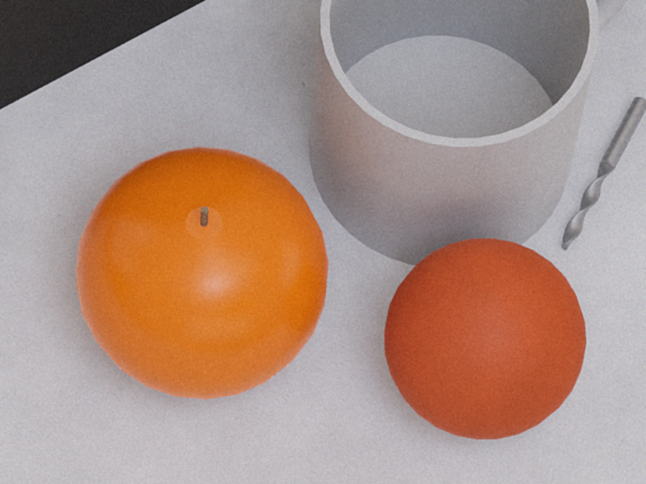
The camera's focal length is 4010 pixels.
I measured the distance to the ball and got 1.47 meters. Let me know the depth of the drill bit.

1.57 meters

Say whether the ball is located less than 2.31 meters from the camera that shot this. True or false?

true

